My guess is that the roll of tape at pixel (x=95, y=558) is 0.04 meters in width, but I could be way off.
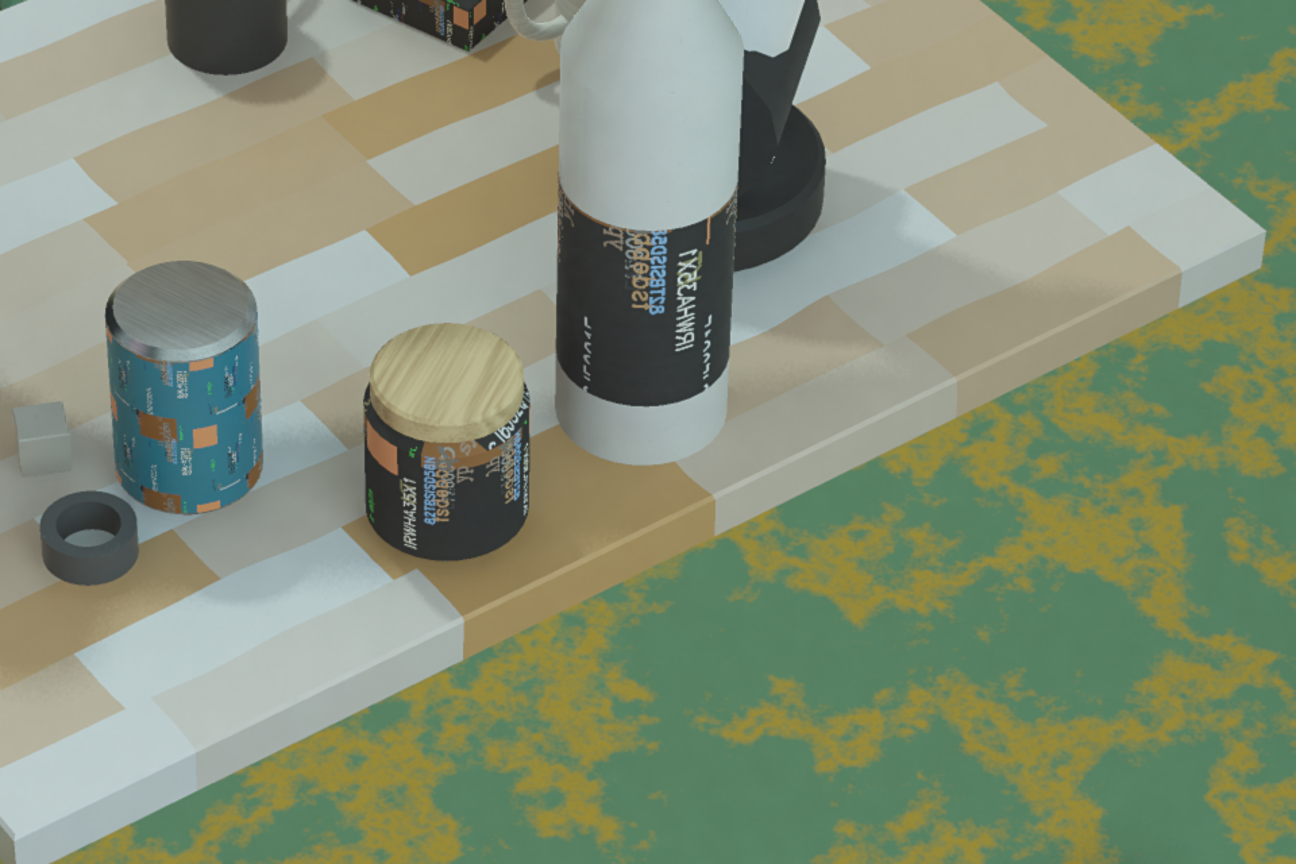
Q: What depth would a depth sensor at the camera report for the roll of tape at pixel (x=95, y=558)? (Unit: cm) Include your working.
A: True size ≈ 4.7 cm
Edge pixels: (40, 541), (136, 535)
Apparent size = √((136 − 40)² + (541 − 535)²) = 96 px
Focal length ≈ 4920 px
Depth = focal length × true size ÷ apparent size = 4920 × 4.7 ÷ 96 = 240.9 cm
